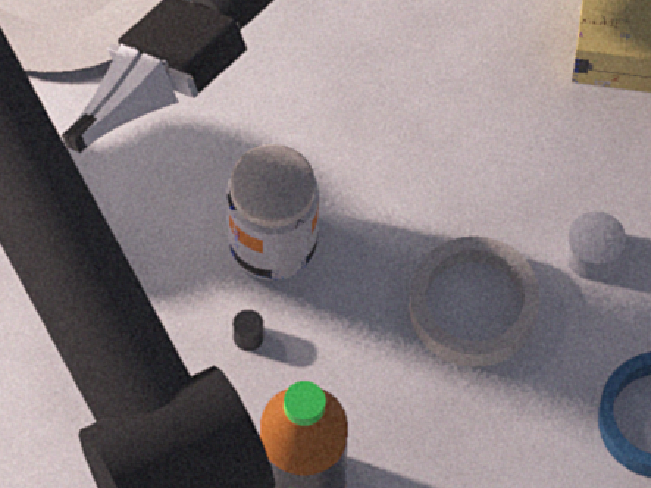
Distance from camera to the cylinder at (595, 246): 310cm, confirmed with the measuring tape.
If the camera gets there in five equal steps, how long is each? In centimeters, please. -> 62
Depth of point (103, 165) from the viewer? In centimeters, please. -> 316
